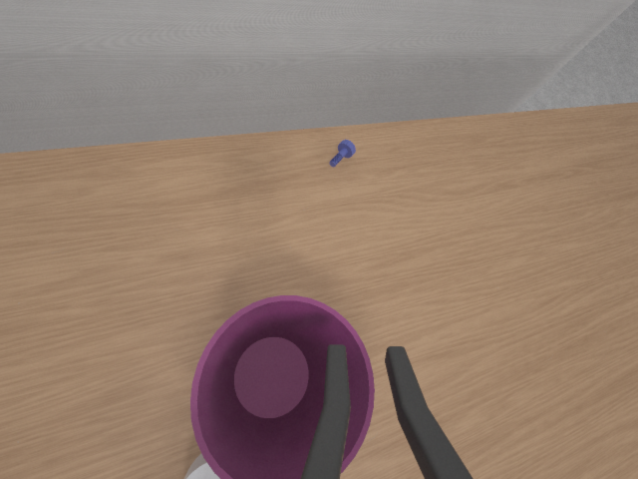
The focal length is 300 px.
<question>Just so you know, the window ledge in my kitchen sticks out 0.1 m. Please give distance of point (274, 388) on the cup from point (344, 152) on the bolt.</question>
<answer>approx. 0.236 m</answer>
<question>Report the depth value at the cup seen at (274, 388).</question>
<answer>approx. 0.234 m</answer>
